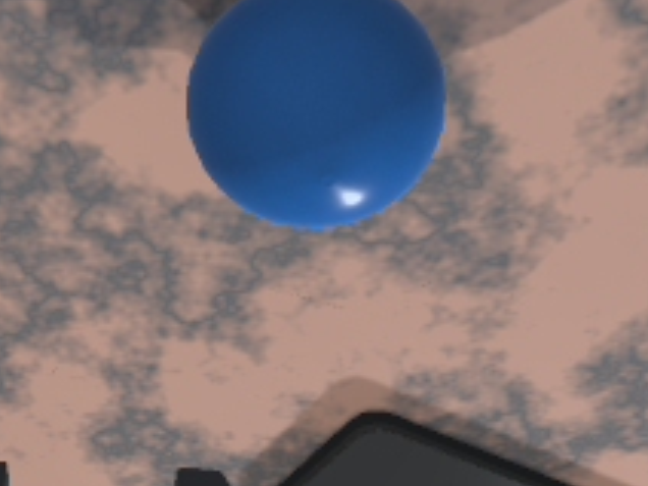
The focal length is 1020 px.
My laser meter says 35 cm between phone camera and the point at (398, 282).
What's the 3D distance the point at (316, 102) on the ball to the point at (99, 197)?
Straight line: 10.8 cm.
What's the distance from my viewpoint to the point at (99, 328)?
Depth: 35 cm.
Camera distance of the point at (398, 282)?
It's 35 cm away.
